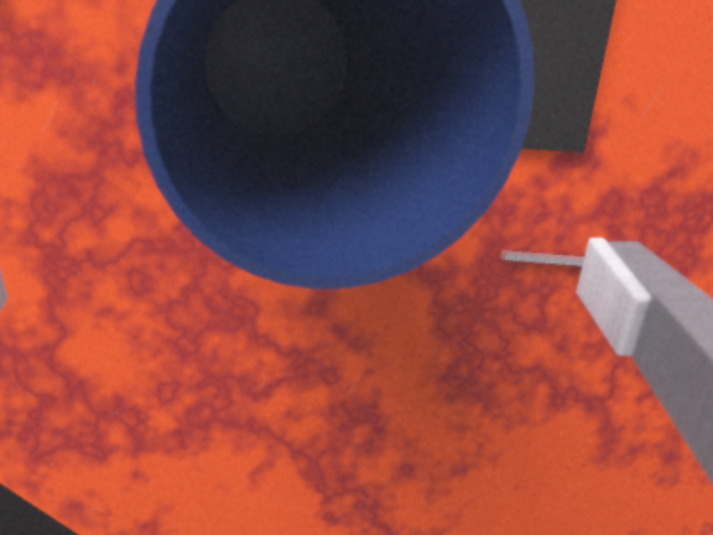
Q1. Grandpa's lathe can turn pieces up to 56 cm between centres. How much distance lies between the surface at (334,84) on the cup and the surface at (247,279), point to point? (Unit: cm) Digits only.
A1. 8

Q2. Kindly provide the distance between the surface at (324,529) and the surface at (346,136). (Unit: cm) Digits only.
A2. 19

